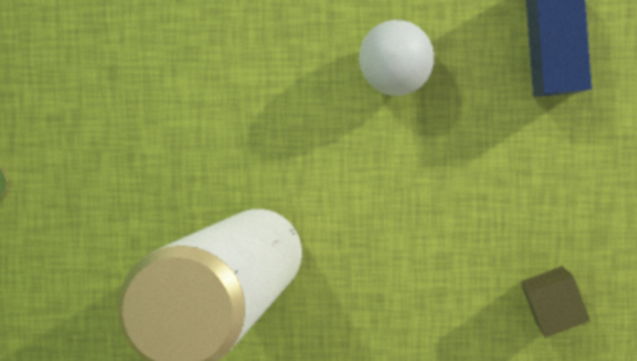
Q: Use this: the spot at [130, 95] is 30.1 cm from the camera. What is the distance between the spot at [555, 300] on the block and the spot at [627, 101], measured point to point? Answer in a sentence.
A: Measured in 3D, the distance from the spot at [555, 300] on the block to the spot at [627, 101] is 9.4 cm.
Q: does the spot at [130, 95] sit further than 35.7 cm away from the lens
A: Nope
